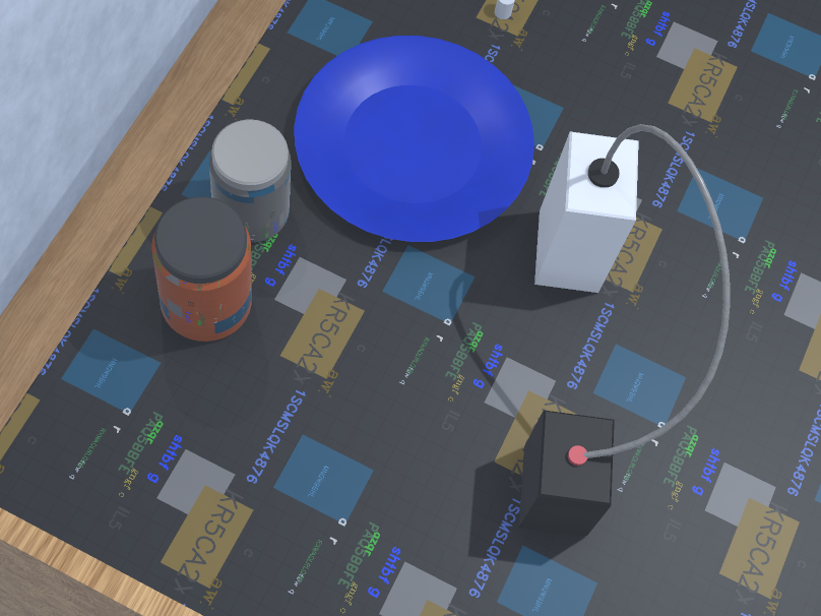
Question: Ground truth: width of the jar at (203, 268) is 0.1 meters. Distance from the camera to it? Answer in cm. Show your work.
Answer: Actual span ≈ 10.0 cm (as stated)
Endpoints: (155, 270), (250, 268)
Apparent span = sqrt((250 - 155)^2 + (270 - 268)^2) = 95 px
Focal length ≈ 1380 px
Distance = focal length * actual span / apparent span = 1380 * 10.0 / 95 = 145.3 cm
